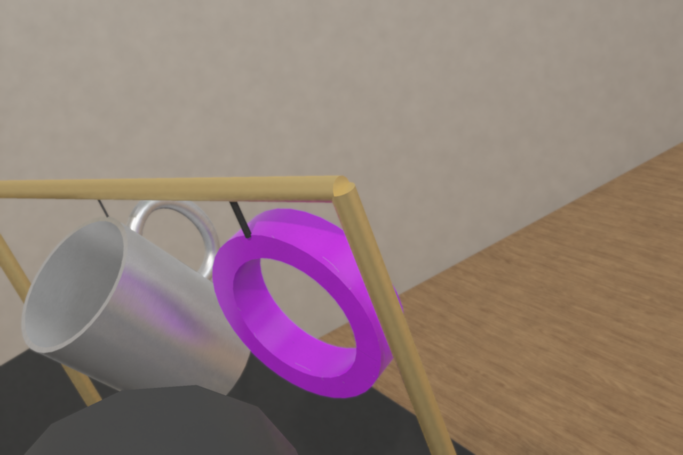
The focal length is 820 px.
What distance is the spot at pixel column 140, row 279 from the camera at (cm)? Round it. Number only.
44
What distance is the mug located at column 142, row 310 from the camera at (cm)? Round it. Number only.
44
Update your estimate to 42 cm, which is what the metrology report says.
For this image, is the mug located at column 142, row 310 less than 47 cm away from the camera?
yes
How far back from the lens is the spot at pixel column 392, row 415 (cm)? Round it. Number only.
89
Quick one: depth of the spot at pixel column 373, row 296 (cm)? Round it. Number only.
35
